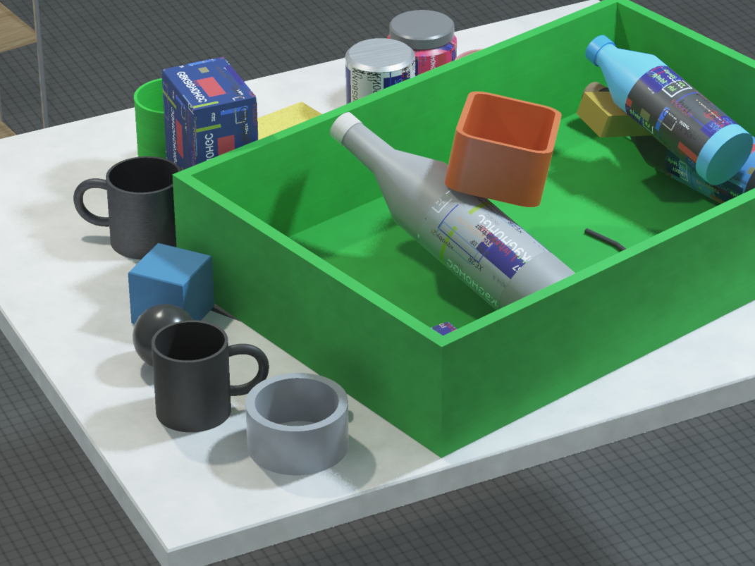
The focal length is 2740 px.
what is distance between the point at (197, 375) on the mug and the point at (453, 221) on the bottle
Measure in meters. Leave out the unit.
0.31

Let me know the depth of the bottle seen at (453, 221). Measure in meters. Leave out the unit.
2.62

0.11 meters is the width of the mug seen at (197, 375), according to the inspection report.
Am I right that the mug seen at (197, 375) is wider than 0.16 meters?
No

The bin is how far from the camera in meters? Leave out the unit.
2.69

